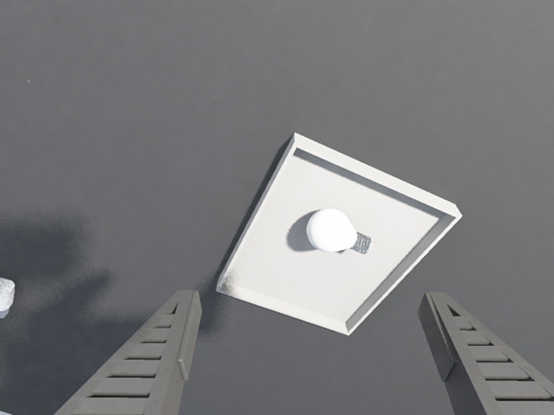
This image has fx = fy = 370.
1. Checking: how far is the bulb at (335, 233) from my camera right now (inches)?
8.3
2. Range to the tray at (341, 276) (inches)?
10.5
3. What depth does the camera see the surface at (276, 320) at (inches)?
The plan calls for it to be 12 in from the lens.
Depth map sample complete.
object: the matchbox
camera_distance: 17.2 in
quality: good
11.9
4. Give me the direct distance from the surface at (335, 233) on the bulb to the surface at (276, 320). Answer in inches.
4.9
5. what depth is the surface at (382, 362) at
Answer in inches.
13
